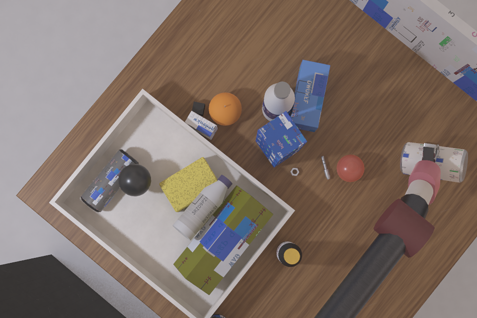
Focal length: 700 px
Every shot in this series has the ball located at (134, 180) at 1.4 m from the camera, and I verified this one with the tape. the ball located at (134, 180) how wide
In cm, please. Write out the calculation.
Depth ≈ 140.0 cm (from the question)
Opposite edges: (118, 180), (150, 180)
Span in the image = 150 - 118 = 32 px
Physical span = depth * span in the image / focal length = 140.0 * 32 / 700 = 6.4 cm
